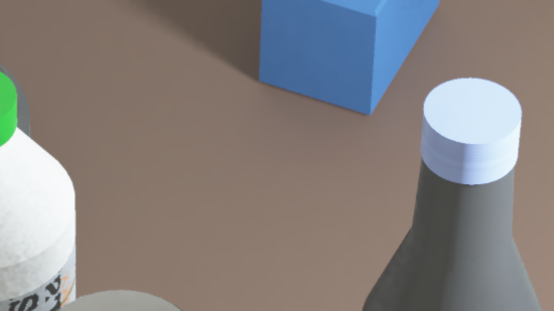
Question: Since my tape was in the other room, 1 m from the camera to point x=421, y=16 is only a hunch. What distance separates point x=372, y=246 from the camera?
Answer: 1.46 m.

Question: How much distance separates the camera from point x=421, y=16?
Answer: 1.54 m.

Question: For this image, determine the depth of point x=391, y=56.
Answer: 1.52 m.

